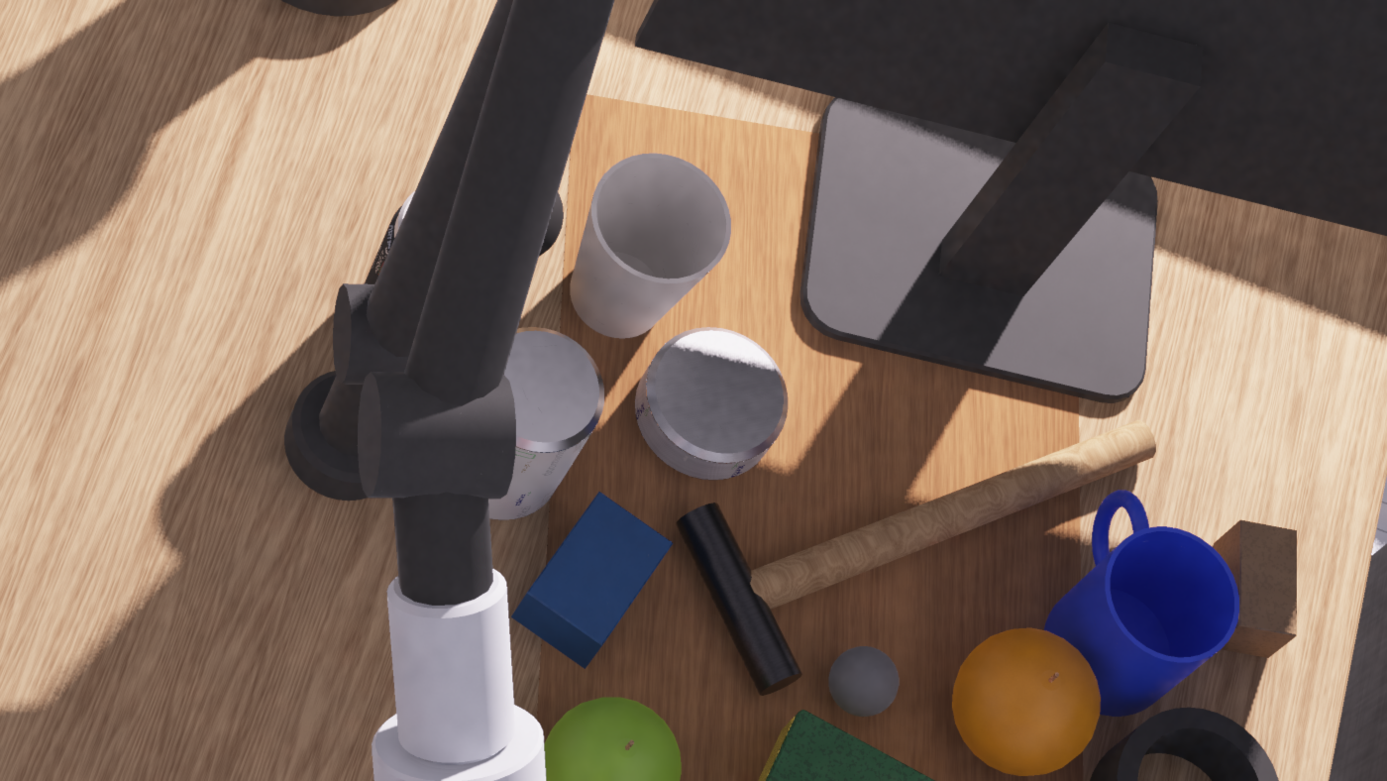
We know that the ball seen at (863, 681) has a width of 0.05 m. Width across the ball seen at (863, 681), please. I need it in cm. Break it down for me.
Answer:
Actual size ≈ 5.0 cm, as given
Answer: 5.0 cm
